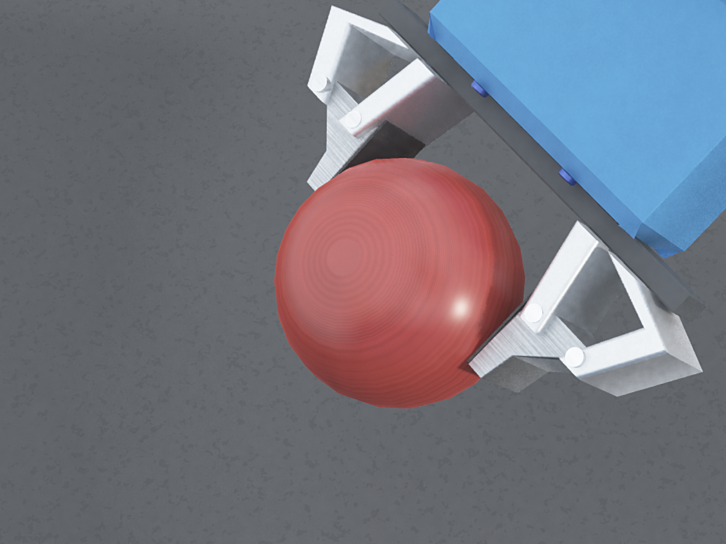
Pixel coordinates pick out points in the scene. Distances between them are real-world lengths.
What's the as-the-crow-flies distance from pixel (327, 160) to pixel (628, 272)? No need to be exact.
Roughly 9 cm.
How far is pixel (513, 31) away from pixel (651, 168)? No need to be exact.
Roughly 5 cm.
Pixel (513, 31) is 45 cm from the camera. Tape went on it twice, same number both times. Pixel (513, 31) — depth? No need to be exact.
45 cm.
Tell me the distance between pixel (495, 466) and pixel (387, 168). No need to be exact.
Roughly 13 cm.
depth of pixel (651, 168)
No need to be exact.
Roughly 42 cm.
